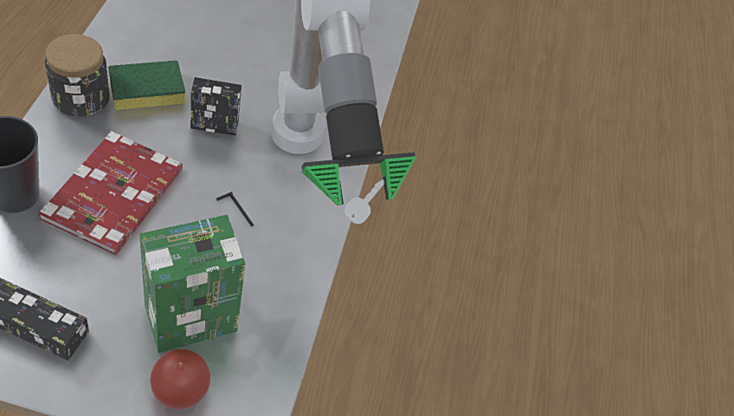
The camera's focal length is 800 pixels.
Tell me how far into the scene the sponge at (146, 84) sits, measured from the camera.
I'd say 1212 mm.
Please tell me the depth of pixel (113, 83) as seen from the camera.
1201 mm from the camera.
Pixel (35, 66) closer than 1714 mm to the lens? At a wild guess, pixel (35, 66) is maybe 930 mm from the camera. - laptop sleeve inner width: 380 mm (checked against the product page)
No.
